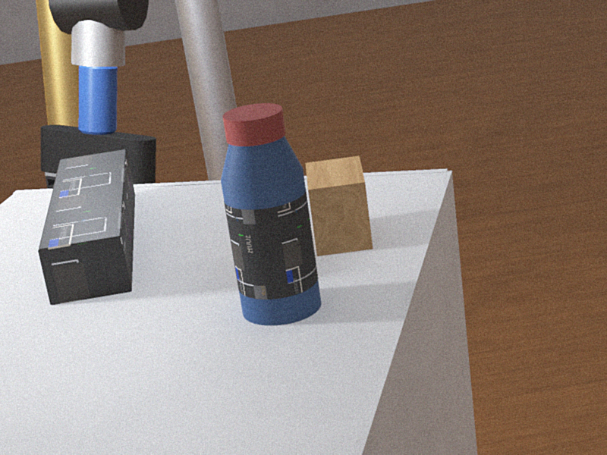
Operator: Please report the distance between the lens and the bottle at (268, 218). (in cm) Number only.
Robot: 58.9
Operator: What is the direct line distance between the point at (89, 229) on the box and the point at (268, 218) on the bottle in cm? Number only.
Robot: 13.9
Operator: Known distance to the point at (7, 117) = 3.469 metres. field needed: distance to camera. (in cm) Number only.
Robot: 346.9
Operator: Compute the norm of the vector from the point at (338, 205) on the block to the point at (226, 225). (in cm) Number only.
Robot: 10.5
